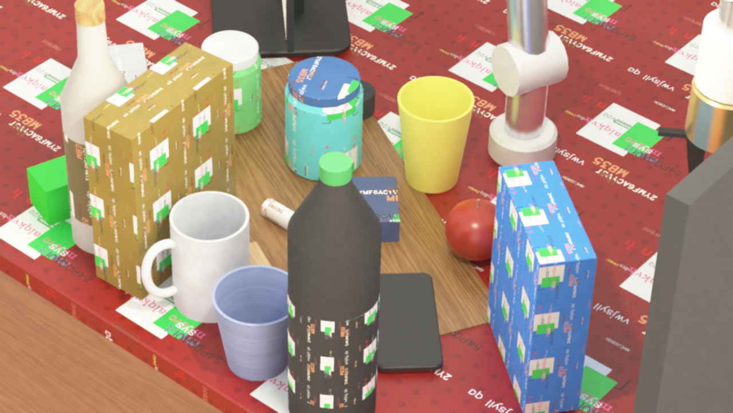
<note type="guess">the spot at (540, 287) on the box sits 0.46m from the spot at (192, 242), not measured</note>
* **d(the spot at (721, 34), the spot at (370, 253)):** 0.38m
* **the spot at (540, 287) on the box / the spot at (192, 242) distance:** 0.37m
